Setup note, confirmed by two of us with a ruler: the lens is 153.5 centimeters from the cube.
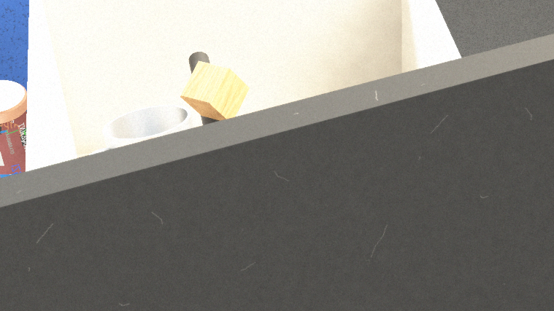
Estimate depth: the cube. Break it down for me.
Depth = 153.5 cm (given)
No estimate is needed, so the answer is 153.5 cm.
